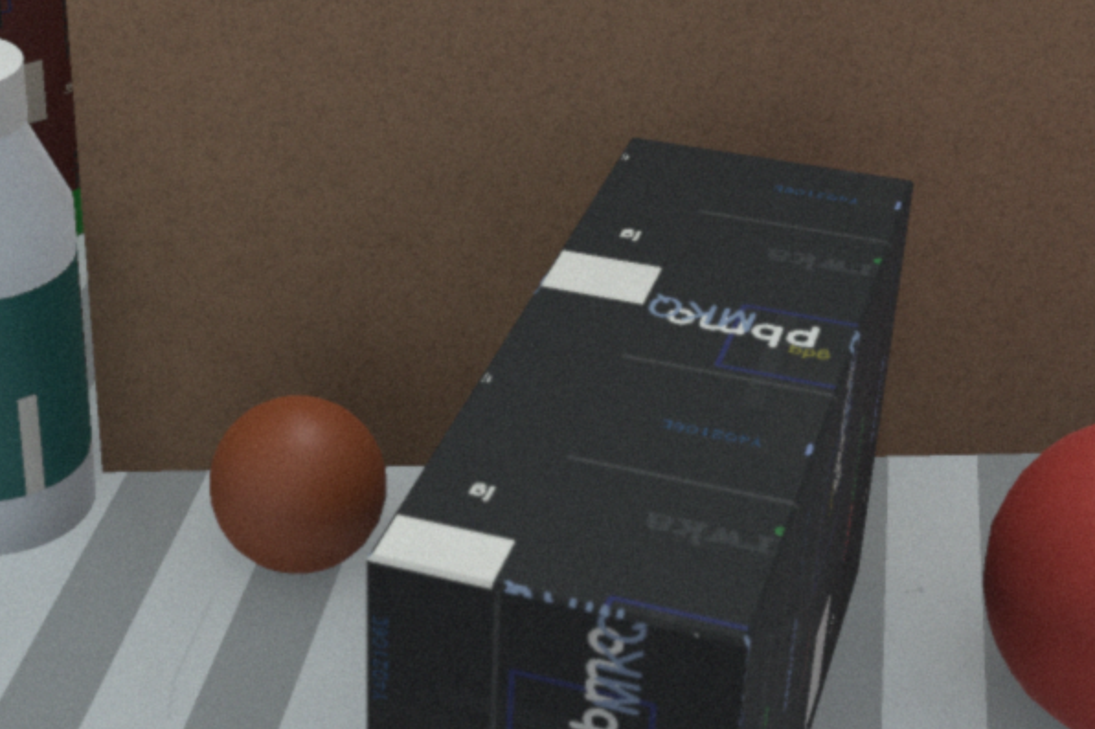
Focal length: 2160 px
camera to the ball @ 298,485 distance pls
18.2 inches.
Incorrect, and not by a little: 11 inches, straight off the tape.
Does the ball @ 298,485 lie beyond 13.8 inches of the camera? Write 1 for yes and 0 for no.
0
